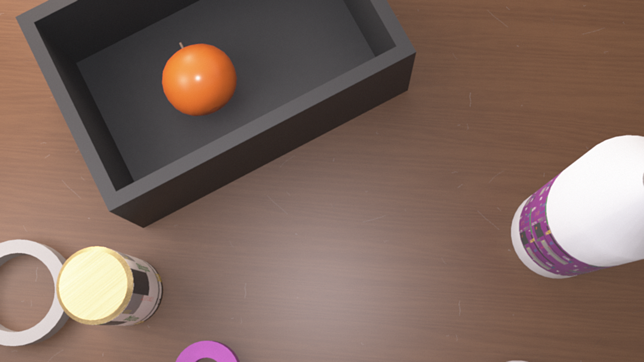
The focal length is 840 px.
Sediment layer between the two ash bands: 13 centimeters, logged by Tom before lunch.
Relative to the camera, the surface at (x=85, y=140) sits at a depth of 73 centimeters.
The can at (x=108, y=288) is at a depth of 71 centimeters.
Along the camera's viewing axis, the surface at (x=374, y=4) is 75 centimeters out.
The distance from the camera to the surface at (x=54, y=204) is 85 centimeters.
